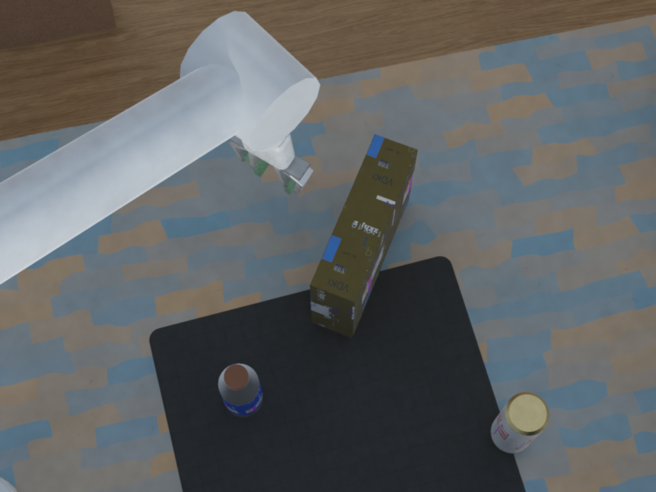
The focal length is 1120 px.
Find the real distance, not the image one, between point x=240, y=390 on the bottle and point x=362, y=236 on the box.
241 mm.
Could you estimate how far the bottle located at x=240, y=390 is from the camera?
1364 mm.
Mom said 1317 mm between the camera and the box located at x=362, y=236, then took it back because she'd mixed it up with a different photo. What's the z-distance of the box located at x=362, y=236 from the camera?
1373 mm.
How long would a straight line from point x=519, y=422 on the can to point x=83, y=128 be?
748 mm.
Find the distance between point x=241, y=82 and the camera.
1023 mm.
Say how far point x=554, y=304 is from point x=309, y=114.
440 mm.
